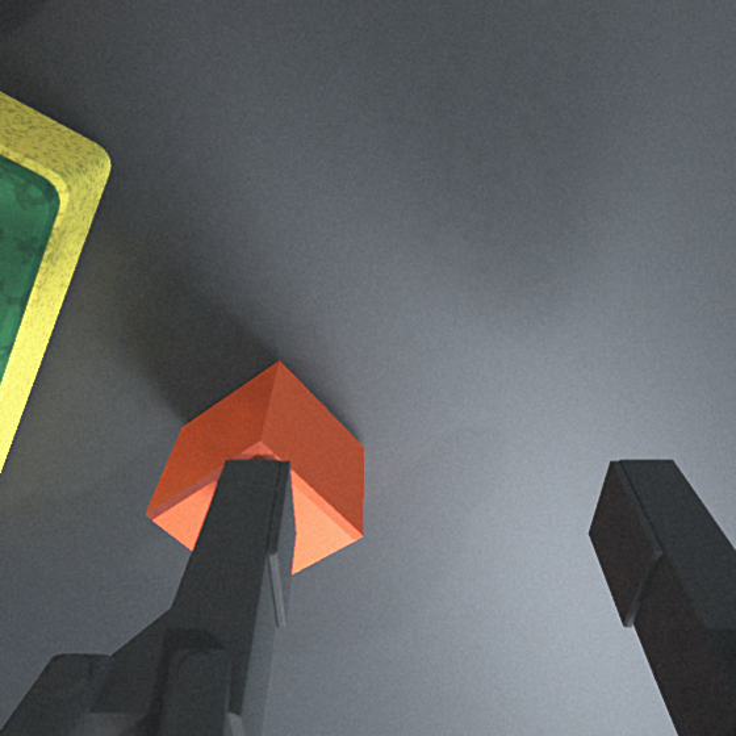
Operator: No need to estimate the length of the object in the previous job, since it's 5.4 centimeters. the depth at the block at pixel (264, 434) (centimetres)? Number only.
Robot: 11.3
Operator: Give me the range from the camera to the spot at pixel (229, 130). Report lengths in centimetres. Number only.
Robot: 11.1
